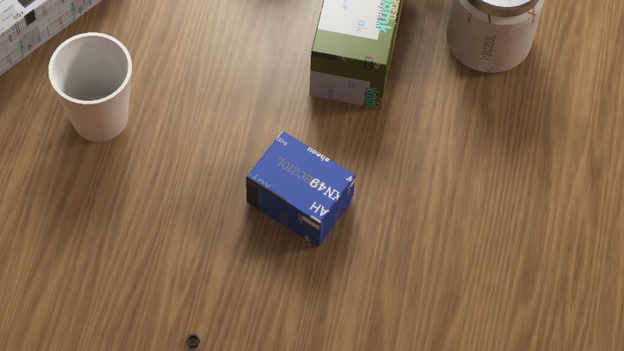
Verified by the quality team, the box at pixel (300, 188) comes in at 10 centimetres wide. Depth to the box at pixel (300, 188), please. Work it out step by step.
True size = 10.0 cm (given)
Edge pixels: (258, 161), (341, 214)
Apparent size = √((341 − 258)² + (214 − 161)²) = 98 px
Focal length ≈ 1490 px
Depth = focal length × true size ÷ apparent size = 1490 × 10.0 ÷ 98 = 152.0 cm
